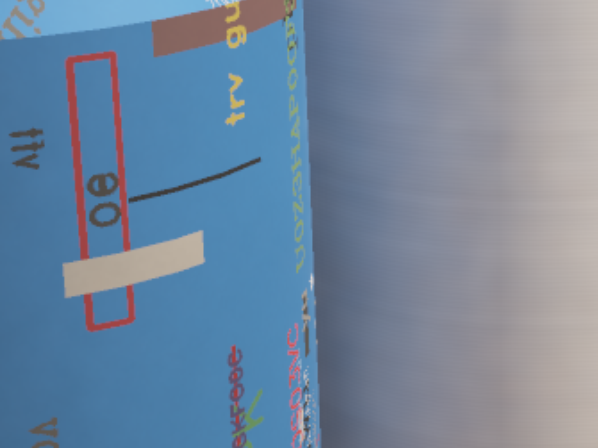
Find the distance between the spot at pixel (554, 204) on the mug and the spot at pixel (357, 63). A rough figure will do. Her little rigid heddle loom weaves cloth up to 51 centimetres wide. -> 3 centimetres
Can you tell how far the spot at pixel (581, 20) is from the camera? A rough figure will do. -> 22 centimetres
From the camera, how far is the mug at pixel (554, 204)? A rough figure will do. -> 23 centimetres
